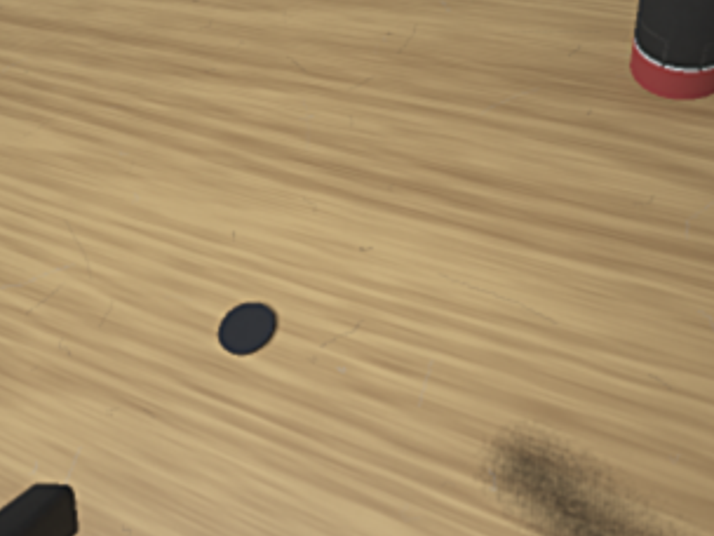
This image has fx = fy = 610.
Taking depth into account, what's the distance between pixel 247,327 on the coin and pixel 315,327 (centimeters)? A straight line from pixel 247,327 on the coin to pixel 315,327 would be 2.5 centimeters long.
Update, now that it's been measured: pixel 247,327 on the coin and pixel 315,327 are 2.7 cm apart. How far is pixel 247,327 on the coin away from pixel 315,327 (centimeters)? The distance from pixel 247,327 on the coin to pixel 315,327 is 2.7 centimeters.
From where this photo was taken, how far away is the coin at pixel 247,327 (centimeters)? In camera coordinates, the coin at pixel 247,327 has a depth of 24.6 centimeters.
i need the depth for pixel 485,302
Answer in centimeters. Measured from the camera, pixel 485,302 is 22.7 centimeters away.
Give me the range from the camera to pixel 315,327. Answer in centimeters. The distance between the lens and pixel 315,327 is 24.1 centimeters.
